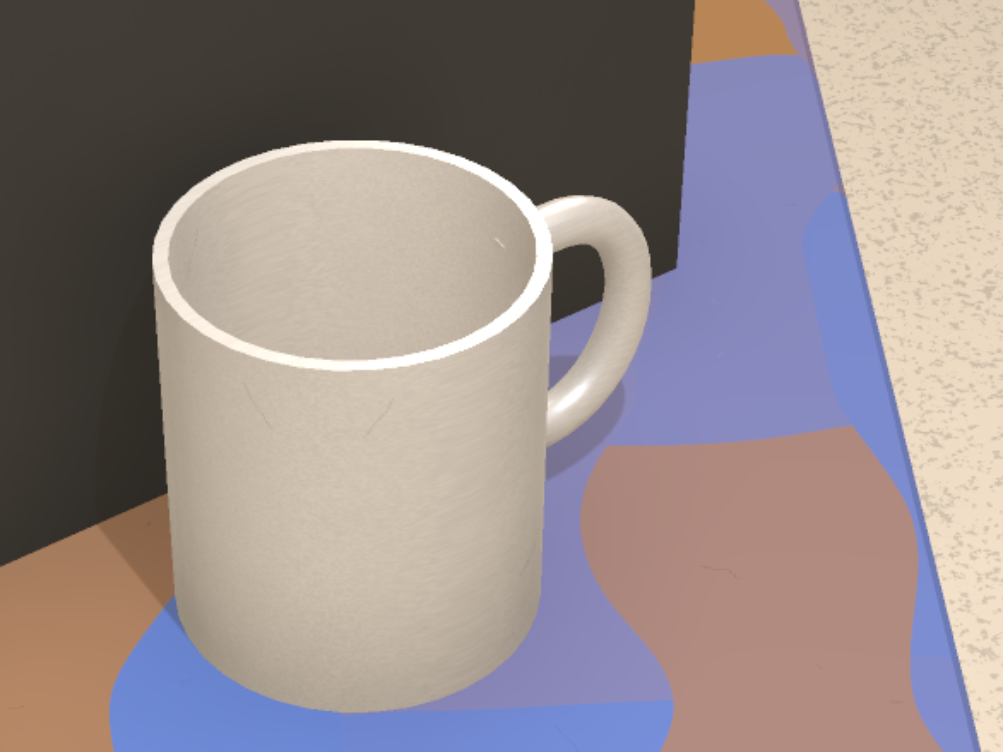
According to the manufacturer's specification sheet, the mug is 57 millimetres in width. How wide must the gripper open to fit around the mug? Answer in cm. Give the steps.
Physical size = 5.7 cm (from the question)
So the width is 5.7 cm.
